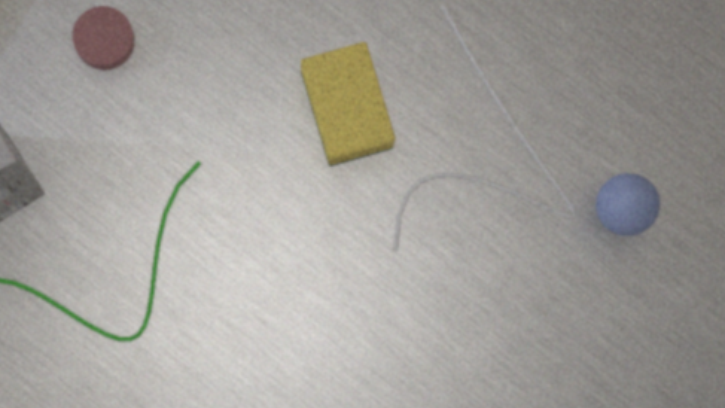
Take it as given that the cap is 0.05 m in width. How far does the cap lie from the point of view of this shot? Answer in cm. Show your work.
Real span: about 5.0 cm, as given
Opposite edges: (74, 47), (131, 28)
Apparent span = sqrt((131 - 74)^2 + (47 - 28)^2) = 60 px
Focal length: about 1430 px
Distance from the camera = focal length * real span / apparent span = 1430 * 5.0 / 60 = 119.2 cm
